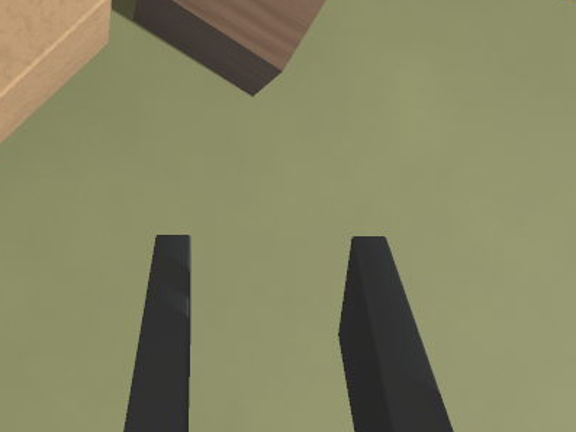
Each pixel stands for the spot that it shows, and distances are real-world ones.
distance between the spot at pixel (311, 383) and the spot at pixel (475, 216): 7 centimeters
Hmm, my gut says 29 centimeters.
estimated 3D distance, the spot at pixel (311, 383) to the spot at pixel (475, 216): 7 centimeters
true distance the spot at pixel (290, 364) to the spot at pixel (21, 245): 9 centimeters
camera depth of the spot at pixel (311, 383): 27 centimeters
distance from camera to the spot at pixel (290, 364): 27 centimeters
